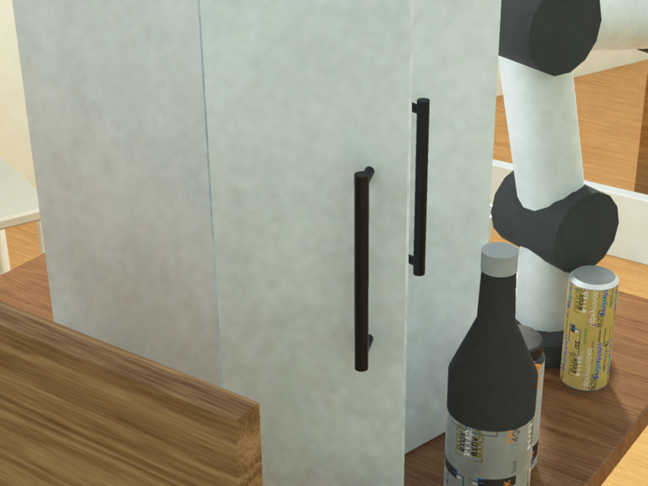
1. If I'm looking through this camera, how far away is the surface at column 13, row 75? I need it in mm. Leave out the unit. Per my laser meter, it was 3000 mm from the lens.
3000
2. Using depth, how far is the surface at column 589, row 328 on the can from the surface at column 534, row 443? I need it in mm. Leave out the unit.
137
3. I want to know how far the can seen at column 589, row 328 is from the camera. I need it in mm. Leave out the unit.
1033
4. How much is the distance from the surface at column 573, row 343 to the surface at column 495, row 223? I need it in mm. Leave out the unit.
134
